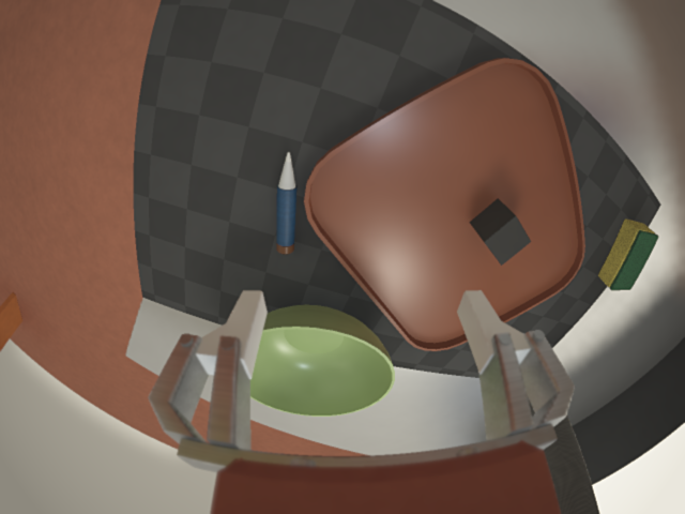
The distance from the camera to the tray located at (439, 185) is 23.8 centimetres.
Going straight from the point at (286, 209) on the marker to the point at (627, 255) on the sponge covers 41.5 centimetres.
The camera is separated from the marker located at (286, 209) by 23.7 centimetres.
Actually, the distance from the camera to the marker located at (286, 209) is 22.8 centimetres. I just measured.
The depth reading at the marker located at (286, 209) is 22.8 centimetres.
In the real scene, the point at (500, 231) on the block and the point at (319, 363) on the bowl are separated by 26.7 centimetres, point to point.
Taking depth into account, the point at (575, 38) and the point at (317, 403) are 49.1 centimetres apart.
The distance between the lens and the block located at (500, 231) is 21.2 centimetres.
